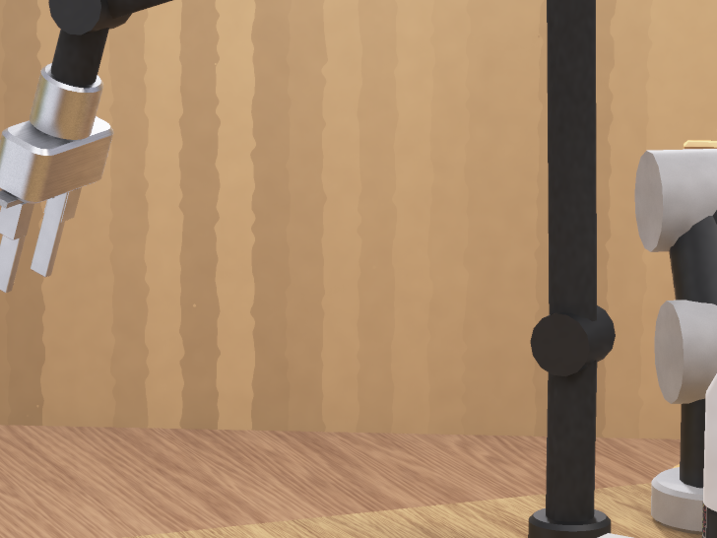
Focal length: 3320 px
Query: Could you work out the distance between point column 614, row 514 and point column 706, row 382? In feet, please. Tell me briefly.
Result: It's about 0.5 feet.
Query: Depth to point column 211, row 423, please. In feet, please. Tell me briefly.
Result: 19.9 feet.
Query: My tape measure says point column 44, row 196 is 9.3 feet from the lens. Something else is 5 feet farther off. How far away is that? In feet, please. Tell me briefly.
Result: Going by the figure you gave, it's 14.3 feet.
